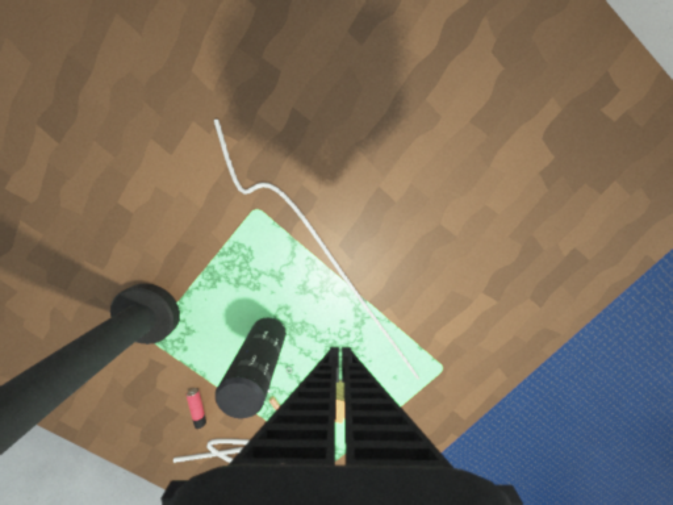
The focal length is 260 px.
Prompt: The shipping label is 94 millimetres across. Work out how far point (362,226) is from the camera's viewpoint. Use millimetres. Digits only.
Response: 365

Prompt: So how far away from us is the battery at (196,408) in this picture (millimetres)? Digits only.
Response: 422

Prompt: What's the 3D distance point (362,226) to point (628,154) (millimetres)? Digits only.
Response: 356

